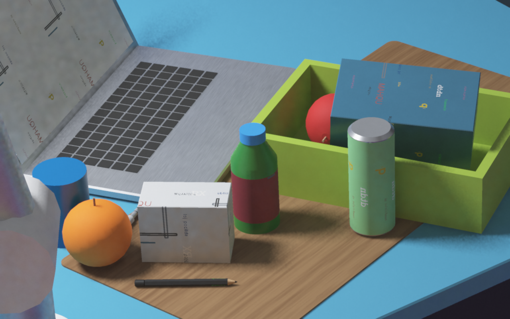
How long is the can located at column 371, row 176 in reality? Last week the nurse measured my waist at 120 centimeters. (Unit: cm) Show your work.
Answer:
Depth ≈ 230.6 cm
Edge pixels: (370, 117), (373, 236)
Apparent span = √((373 − 370)² + (236 − 117)²) = 119 px
Focal length ≈ 2010 px
Real span = depth × apparent span ÷ focal length = 230.6 × 119 ÷ 2010 = 13.7 cm
